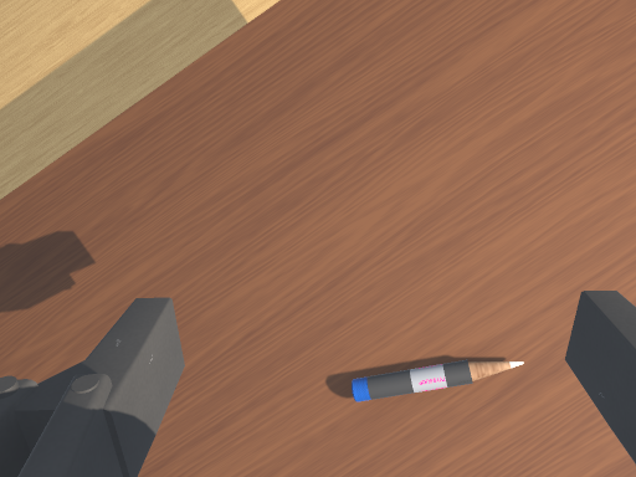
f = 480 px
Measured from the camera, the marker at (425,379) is 29.9 cm away.
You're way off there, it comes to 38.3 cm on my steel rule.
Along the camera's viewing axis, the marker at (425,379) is 38.3 cm out.
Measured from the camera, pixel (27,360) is 50.7 cm away.
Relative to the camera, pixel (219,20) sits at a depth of 161.2 cm.
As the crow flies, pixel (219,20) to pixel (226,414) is 148.1 cm.
